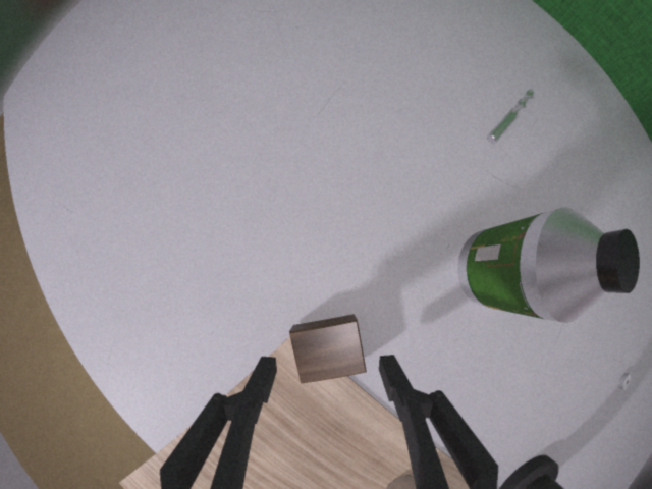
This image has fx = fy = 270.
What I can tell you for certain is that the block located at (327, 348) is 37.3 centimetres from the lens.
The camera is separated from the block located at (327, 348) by 37.3 centimetres.
